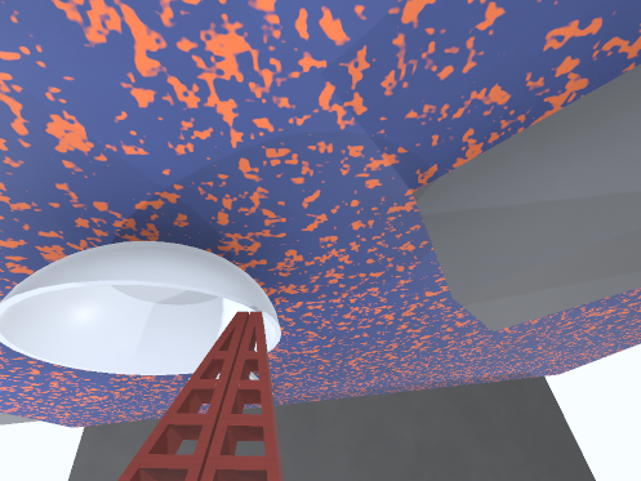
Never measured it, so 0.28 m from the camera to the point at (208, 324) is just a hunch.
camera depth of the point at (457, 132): 0.12 m
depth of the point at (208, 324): 0.21 m
